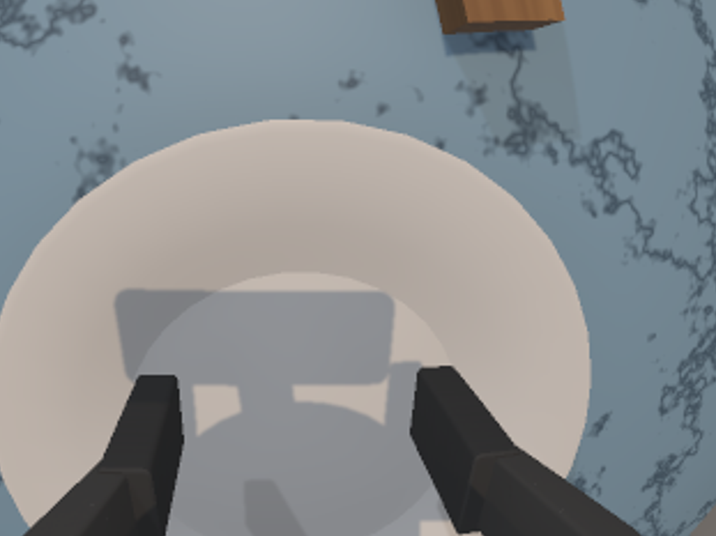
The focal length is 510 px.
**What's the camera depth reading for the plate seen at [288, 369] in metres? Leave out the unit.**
0.144

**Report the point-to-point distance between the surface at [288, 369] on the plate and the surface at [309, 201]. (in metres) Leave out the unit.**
0.05

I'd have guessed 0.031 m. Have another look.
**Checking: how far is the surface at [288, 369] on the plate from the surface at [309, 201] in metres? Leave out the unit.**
0.05

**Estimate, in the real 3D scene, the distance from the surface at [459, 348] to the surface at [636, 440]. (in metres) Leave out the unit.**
0.106

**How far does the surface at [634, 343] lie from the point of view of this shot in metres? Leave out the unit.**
0.172

